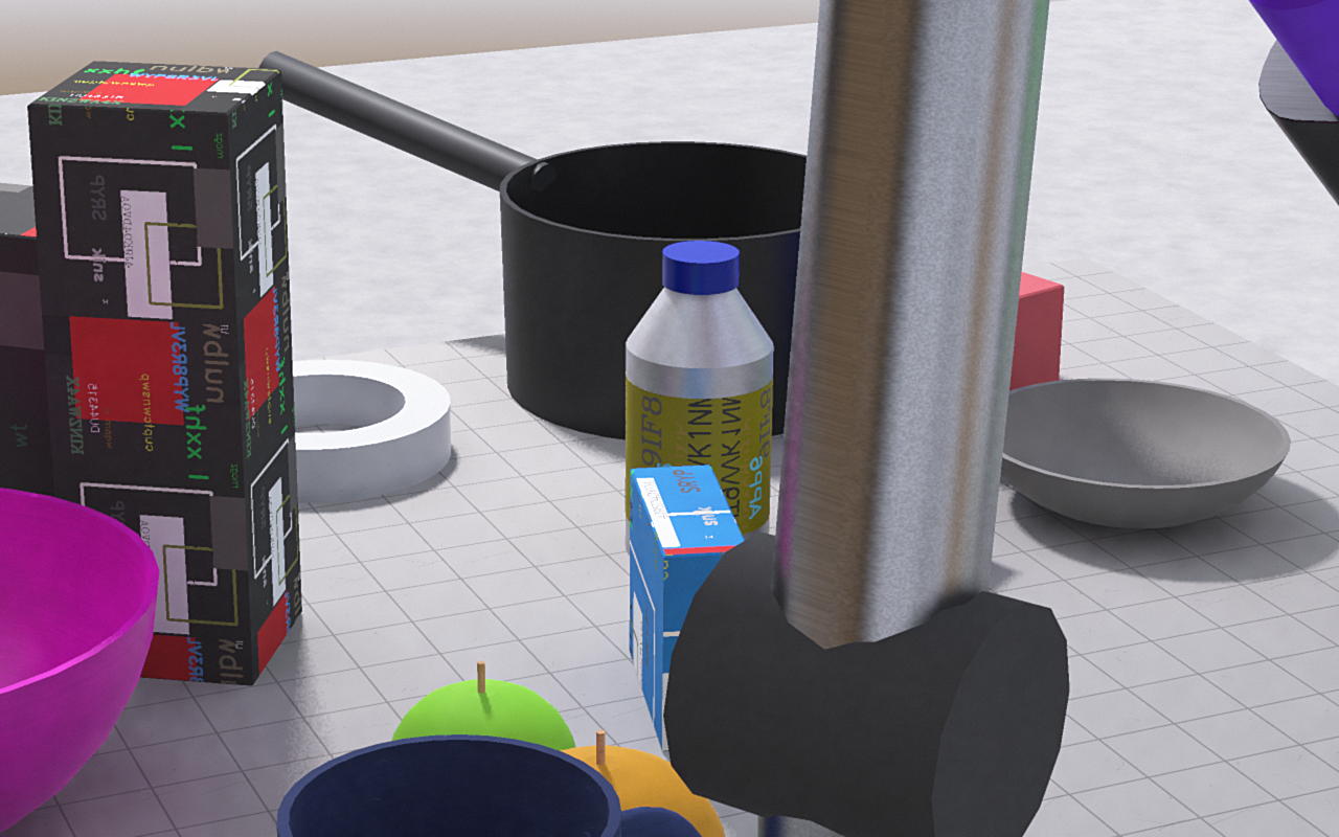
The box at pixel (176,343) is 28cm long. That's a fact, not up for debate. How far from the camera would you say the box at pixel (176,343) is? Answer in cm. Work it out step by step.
Actual size ≈ 28.0 cm (given)
Edge pixels: (153, 64), (177, 679)
Apparent size = √((177 - 153)² + (679 - 64)²) = 615 px
Focal length ≈ 2850 px
Distance from the camera = focal length · actual size / apparent size = 2850 · 28.0 / 615 = 129.8 cm
